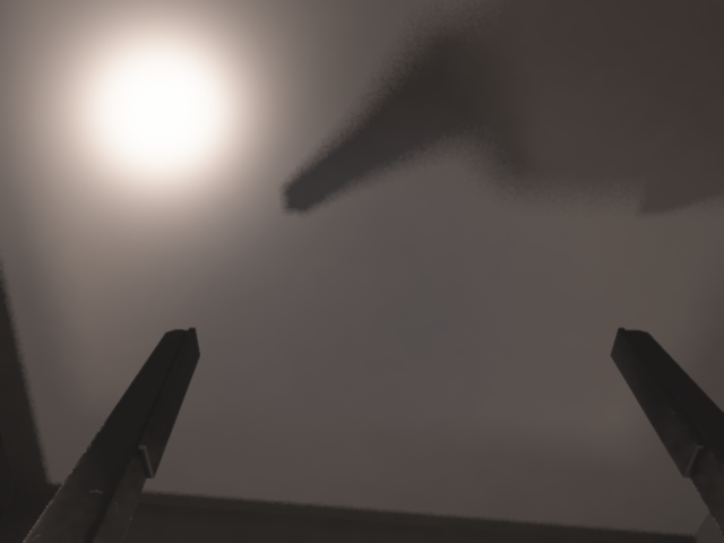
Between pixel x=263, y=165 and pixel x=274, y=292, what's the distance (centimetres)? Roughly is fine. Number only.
4
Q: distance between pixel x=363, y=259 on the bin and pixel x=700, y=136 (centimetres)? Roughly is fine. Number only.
9
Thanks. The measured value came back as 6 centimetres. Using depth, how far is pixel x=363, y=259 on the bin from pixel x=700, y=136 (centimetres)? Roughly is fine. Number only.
6
